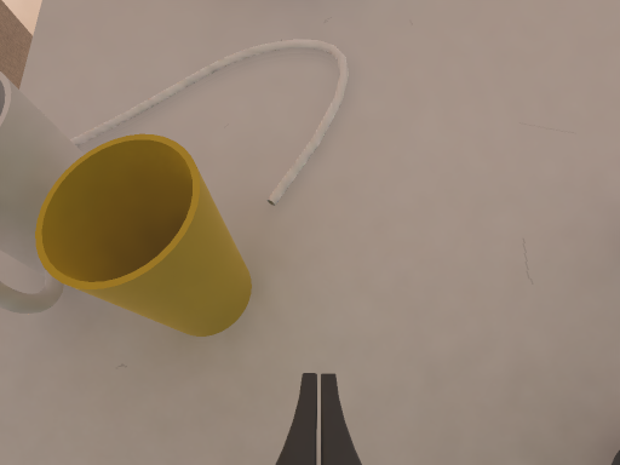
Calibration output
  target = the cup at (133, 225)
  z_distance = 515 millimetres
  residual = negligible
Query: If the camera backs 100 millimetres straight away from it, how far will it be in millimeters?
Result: That comes to 615 millimetres.
